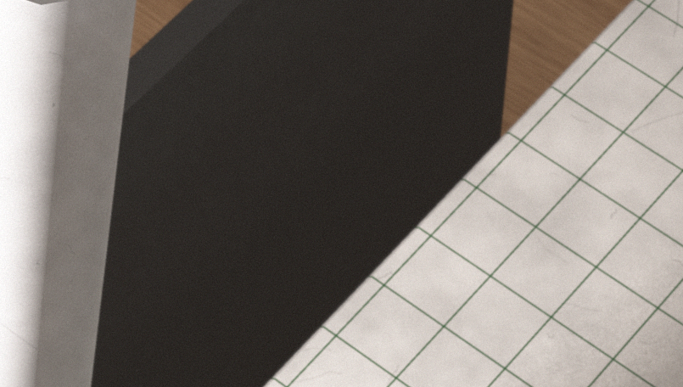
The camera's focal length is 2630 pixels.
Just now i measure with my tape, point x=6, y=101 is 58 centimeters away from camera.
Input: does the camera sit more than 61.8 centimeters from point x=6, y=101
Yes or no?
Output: no
